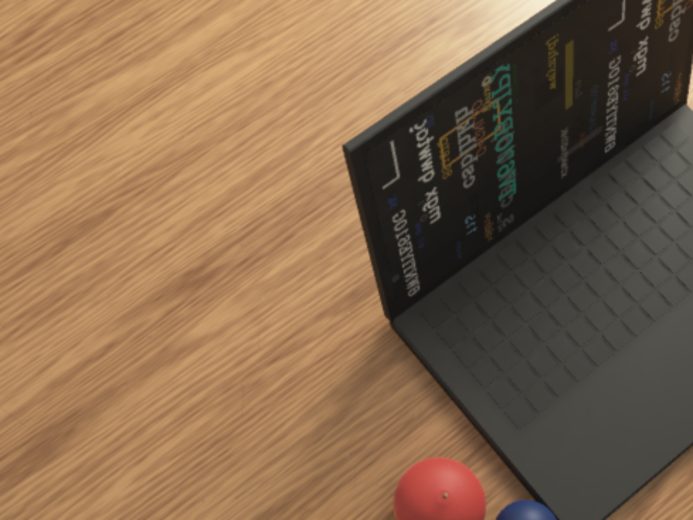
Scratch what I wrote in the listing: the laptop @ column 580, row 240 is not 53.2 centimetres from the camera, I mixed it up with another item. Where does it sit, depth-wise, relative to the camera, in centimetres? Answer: 77.9
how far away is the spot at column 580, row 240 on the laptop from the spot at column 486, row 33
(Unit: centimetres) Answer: 20.4
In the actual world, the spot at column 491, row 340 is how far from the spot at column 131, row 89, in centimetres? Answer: 35.6
